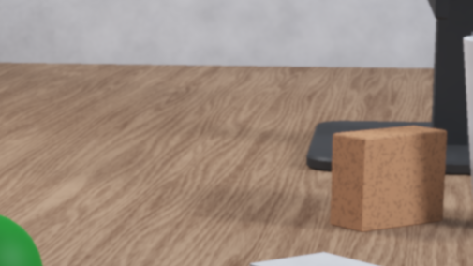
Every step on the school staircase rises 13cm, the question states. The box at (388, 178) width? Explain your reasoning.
Distance from the camera: about 97.4 cm
Opposite edges: (331, 177), (443, 180)
Size in pixels = sqrt((443 - 331)^2 + (180 - 177)^2) = 112 px
Focal length: about 1650 px
Physical size = distance from the camera * size in pixels / focal length = 97.4 * 112 / 1650 = 6.6 cm
